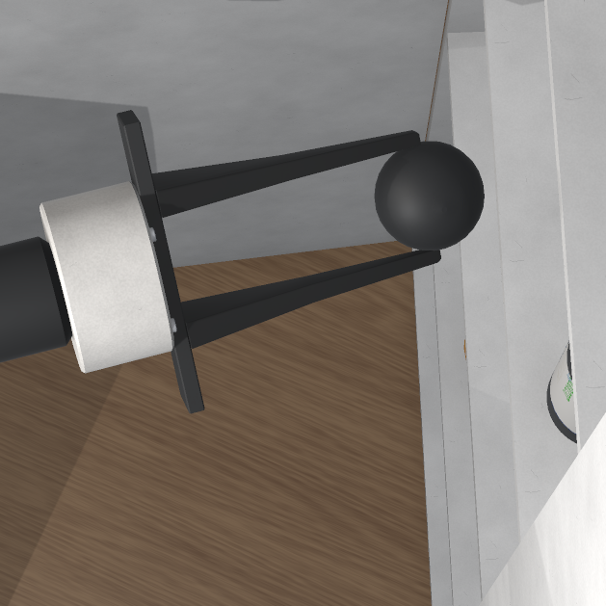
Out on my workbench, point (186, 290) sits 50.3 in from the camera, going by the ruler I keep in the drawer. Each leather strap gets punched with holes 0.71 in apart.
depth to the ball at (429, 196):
23.1 in
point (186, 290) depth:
50.3 in
